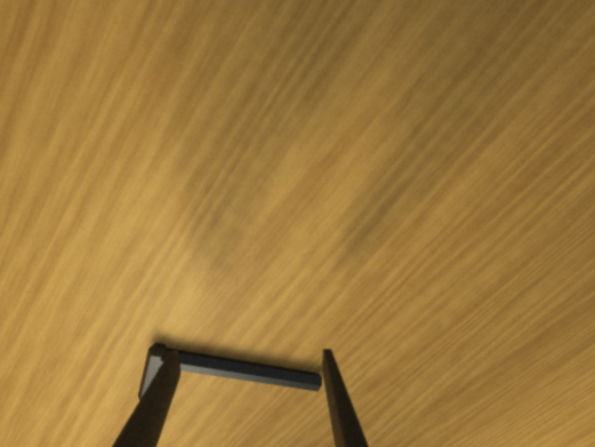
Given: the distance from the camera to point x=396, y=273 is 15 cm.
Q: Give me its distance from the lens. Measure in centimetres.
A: It's 15 cm away.
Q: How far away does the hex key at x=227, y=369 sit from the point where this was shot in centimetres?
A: The depth is 15.2 cm.
